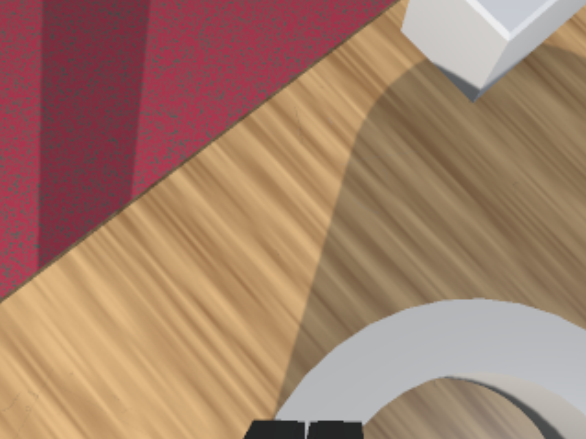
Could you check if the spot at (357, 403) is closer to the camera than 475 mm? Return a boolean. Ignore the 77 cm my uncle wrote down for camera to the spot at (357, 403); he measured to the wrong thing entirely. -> true
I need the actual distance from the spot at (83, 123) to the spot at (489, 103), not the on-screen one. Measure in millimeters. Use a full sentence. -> The spot at (83, 123) and the spot at (489, 103) are 1043 mm apart.
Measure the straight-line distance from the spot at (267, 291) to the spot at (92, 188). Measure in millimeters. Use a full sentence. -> In the real scene, the spot at (267, 291) and the spot at (92, 188) are separated by 991 mm, point to point.
